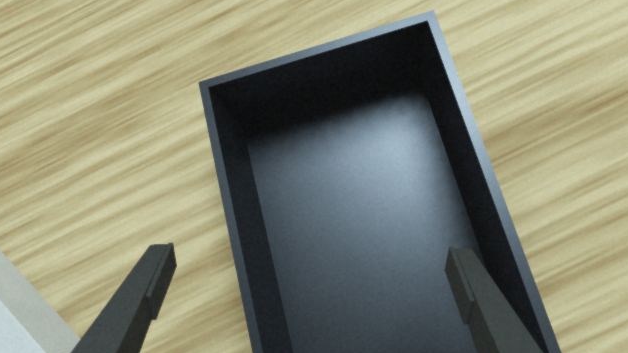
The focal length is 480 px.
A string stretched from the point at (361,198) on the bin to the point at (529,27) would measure 114 millimetres.
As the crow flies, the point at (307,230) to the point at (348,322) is 43 millimetres.
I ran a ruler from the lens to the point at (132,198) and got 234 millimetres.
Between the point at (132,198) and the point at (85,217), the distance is 25 millimetres.
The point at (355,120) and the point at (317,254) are 64 millimetres apart.
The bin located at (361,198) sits 214 millimetres from the camera.
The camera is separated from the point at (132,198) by 234 millimetres.
